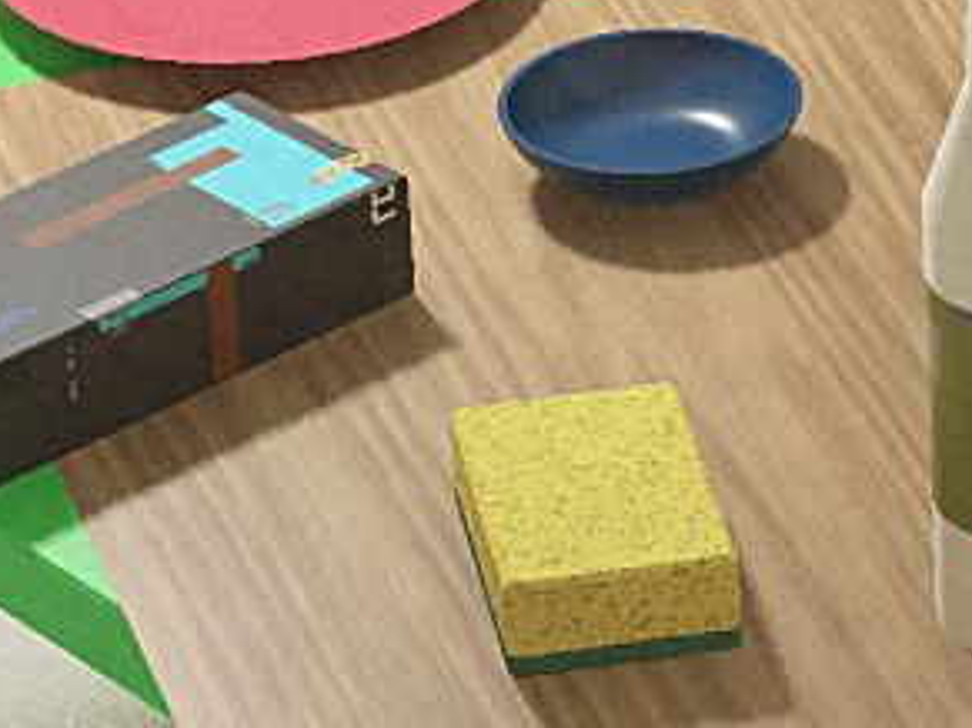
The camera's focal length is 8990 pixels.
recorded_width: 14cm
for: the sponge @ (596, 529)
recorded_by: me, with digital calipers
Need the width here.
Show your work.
Actual size = 14.0 cm (from the question)
No estimate is needed, so the answer is 14.0 cm.
